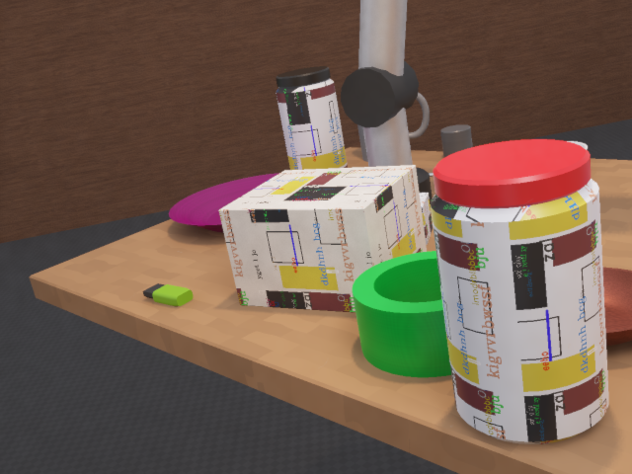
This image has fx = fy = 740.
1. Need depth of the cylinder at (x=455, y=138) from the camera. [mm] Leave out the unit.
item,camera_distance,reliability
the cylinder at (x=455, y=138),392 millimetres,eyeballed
985
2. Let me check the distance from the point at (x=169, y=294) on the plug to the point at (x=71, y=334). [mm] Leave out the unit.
2360
